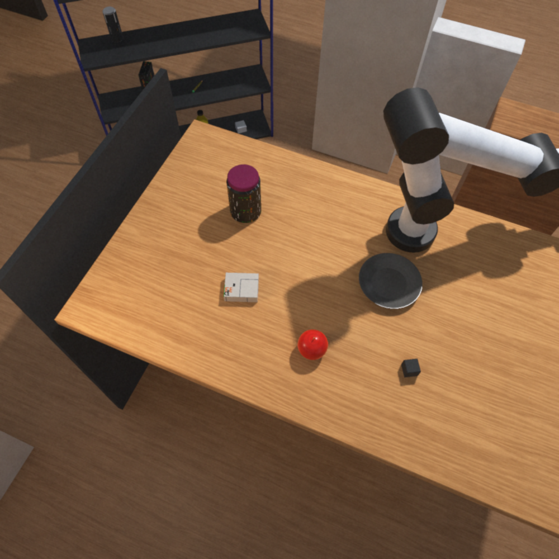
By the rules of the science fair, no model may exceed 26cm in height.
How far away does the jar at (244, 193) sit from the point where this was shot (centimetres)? 128.4
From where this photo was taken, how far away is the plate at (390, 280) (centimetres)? 131.2
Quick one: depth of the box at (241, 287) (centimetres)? 127.3
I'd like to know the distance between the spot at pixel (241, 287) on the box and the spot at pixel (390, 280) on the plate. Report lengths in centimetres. 37.7
